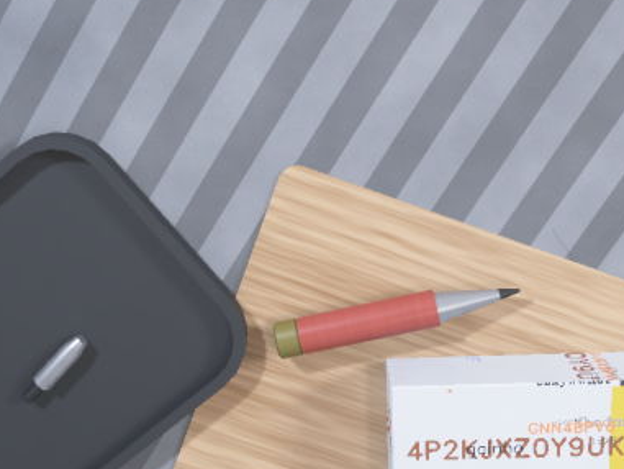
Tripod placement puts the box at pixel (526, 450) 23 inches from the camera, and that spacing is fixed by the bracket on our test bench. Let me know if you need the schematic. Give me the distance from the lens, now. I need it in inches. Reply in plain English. It's 23 inches away.
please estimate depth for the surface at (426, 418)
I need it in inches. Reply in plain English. The depth is 22.8 inches.
